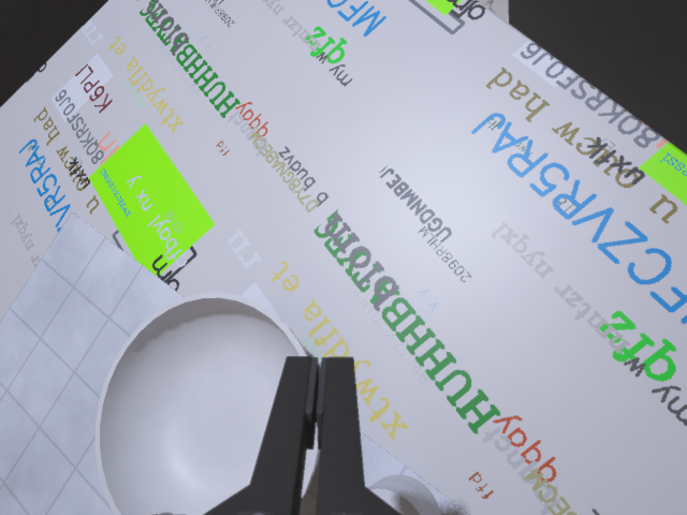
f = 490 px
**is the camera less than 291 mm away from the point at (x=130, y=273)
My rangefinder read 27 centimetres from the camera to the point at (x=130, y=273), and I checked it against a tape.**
yep

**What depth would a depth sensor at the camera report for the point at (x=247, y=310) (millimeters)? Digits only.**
217

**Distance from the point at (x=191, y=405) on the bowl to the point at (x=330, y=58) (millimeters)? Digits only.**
193

